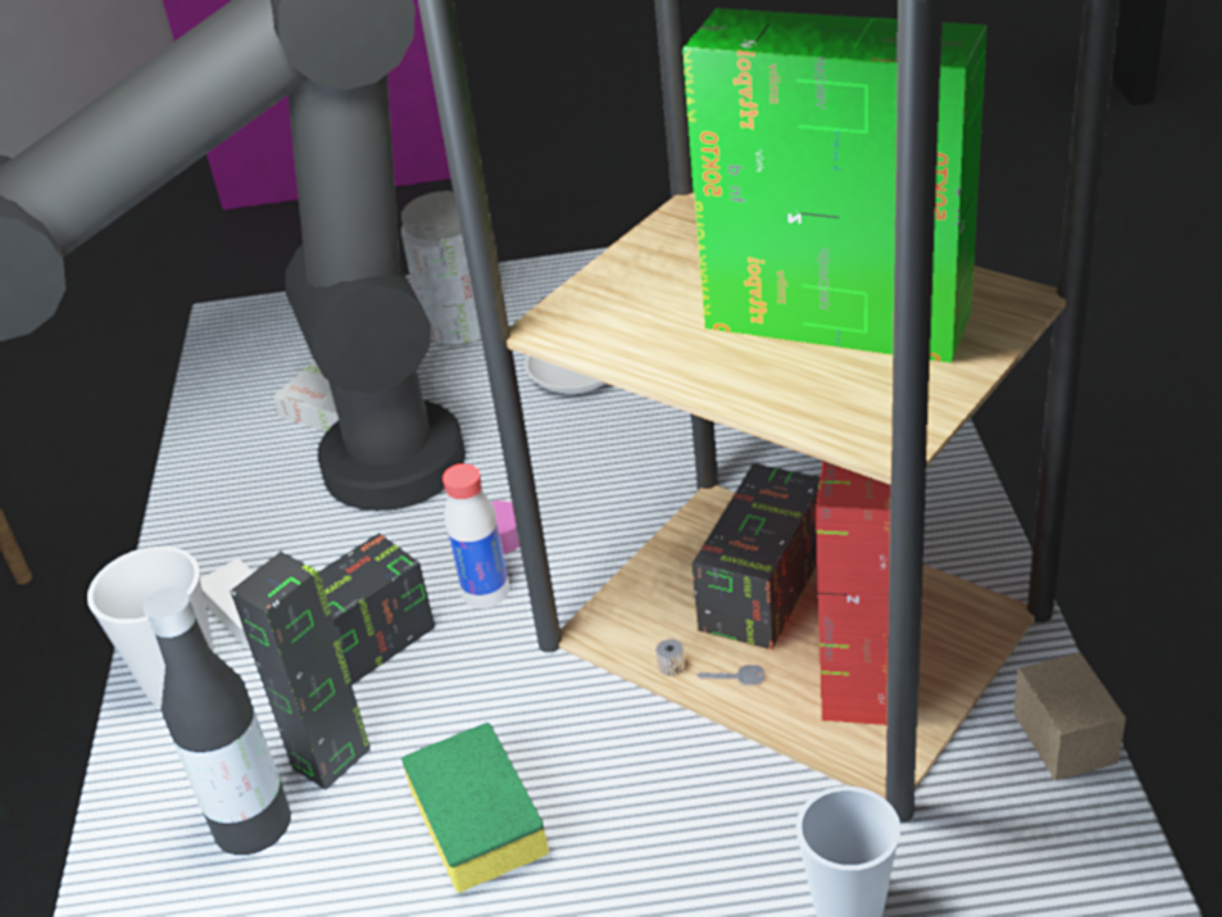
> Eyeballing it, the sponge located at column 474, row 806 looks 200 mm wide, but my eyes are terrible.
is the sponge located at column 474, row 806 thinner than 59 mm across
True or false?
false
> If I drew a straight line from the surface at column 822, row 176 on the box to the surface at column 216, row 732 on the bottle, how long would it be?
about 550 mm
